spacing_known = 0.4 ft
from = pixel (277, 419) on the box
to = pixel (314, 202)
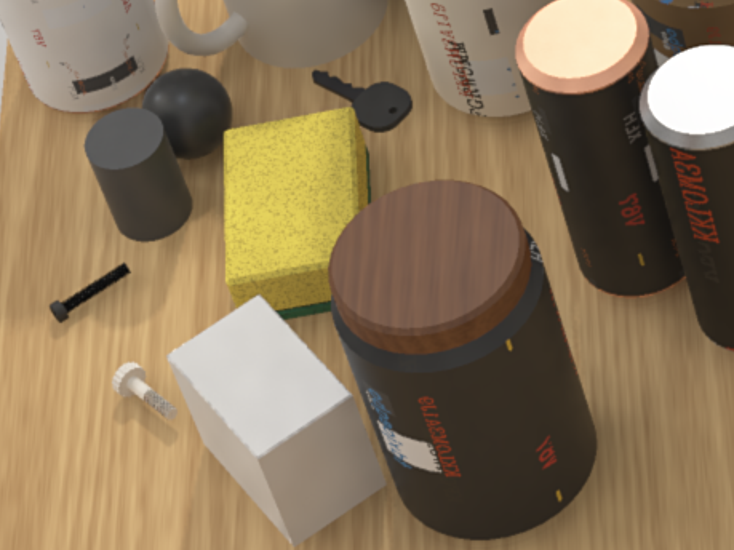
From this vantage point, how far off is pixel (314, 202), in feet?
Along the camera's viewing axis, pixel (314, 202) is 4.8 ft out.
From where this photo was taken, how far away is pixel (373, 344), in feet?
The z-distance from the camera to pixel (373, 344) is 4.3 ft.
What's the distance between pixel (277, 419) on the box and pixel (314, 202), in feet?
Pixel (277, 419) on the box and pixel (314, 202) are 0.4 ft apart.
